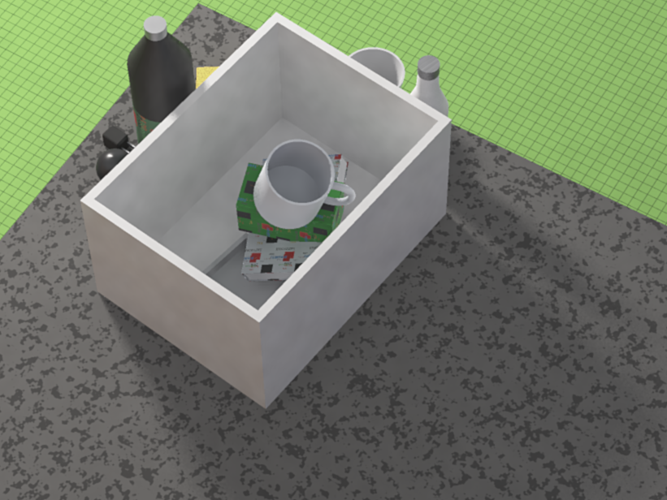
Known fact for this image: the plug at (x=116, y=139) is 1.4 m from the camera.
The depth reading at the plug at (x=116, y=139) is 1.4 m.
